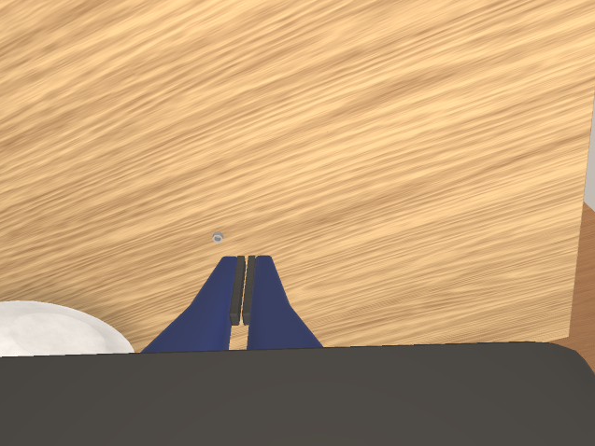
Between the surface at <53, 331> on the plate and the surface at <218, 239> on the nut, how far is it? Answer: 26.3 cm
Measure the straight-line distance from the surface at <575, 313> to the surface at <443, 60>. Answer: 192 cm
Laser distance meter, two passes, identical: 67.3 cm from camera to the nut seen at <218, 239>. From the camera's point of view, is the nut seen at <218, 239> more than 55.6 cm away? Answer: Yes
